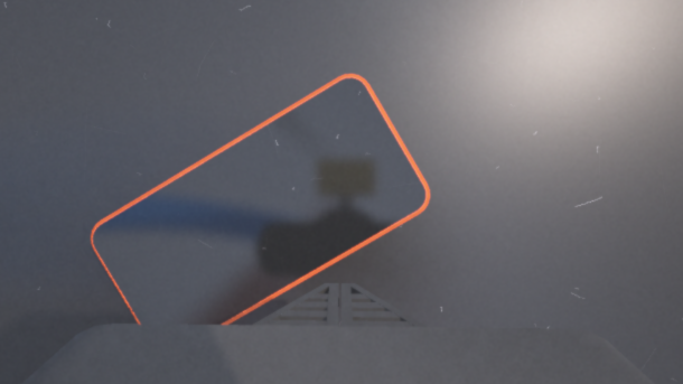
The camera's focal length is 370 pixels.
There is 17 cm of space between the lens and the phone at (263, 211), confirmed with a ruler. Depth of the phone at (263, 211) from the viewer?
17 cm.

